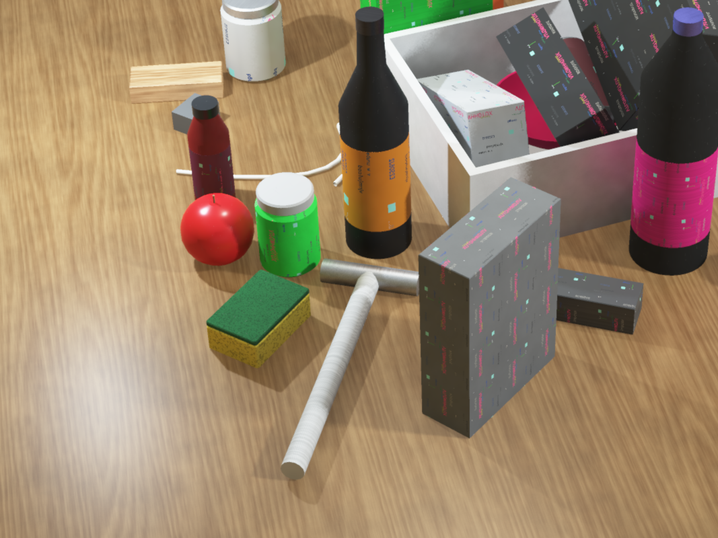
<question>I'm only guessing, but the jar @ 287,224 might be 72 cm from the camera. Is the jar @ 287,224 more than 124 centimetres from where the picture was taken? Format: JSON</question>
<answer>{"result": true}</answer>
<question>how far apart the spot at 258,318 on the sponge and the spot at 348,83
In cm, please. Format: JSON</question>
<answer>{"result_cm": 27}</answer>
